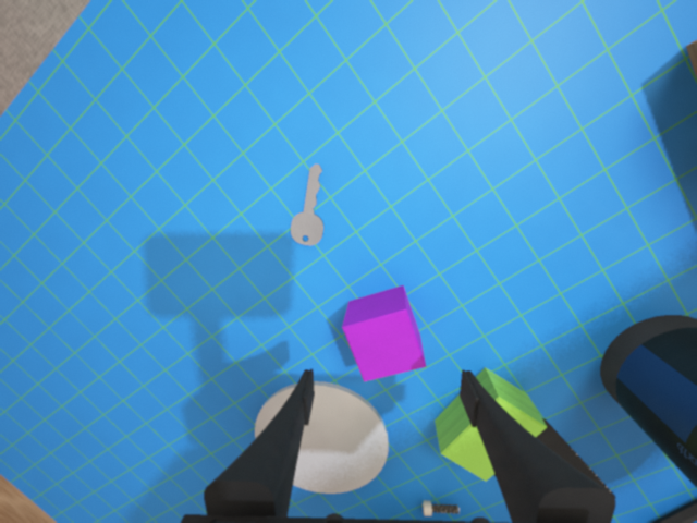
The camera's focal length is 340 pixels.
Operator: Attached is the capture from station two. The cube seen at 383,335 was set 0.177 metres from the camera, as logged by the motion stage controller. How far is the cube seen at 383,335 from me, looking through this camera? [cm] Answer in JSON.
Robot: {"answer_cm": 17.7}
